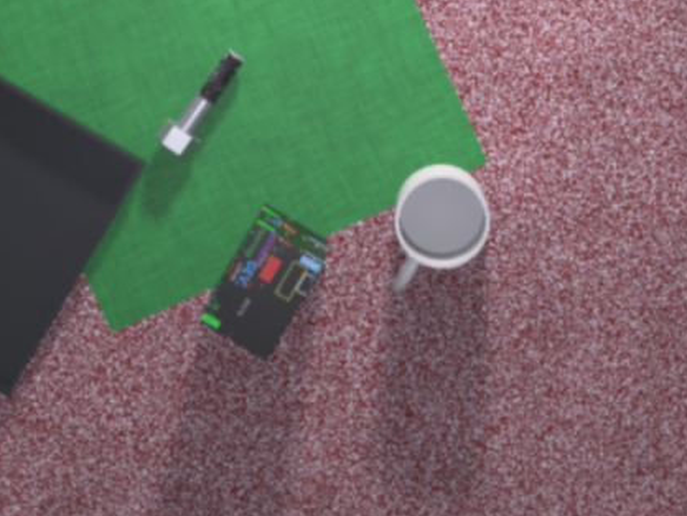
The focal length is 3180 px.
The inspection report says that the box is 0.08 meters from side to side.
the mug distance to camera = 3.34 meters
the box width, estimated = 0.08 meters
